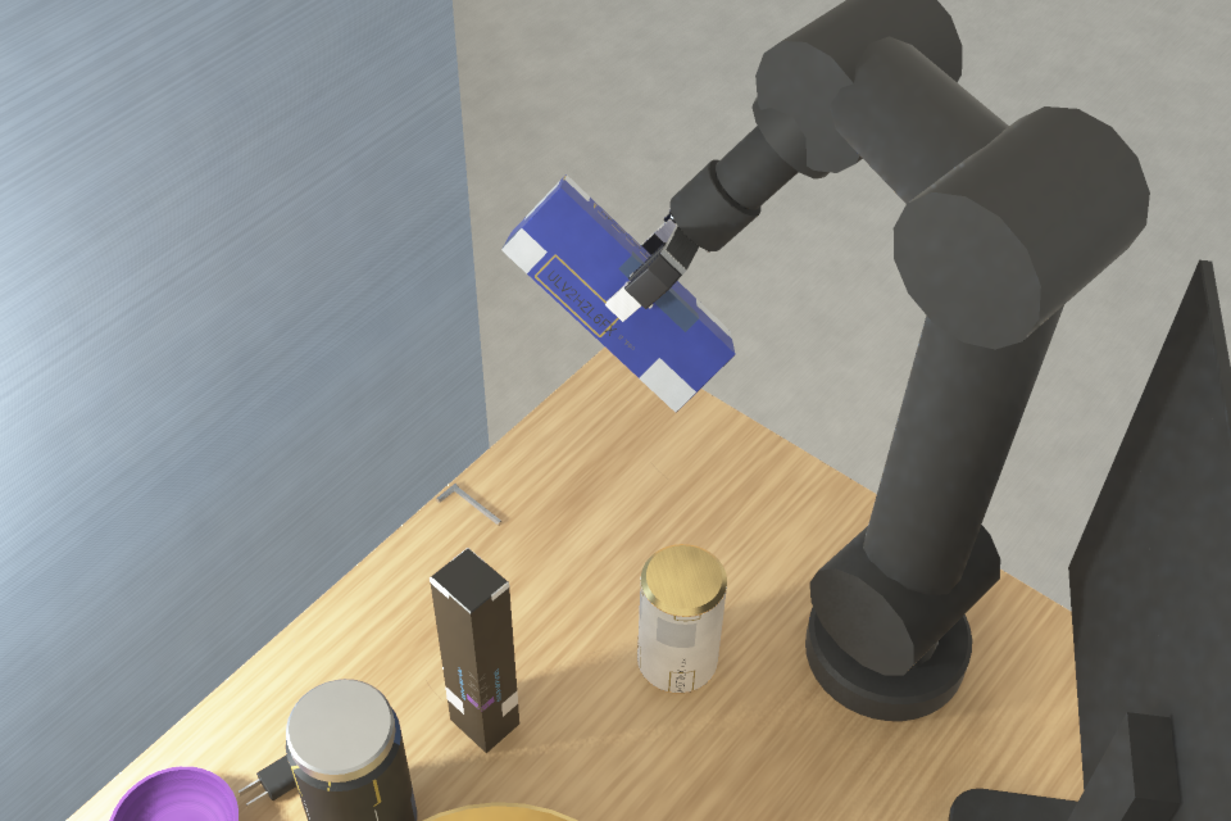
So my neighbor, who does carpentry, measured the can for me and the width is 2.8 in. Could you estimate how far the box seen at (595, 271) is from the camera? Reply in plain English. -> The box seen at (595, 271) sits 52 in from the camera.
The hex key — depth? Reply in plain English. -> Relative to the camera, the hex key sits at a depth of 58.9 in.
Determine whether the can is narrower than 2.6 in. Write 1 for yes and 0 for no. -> 0
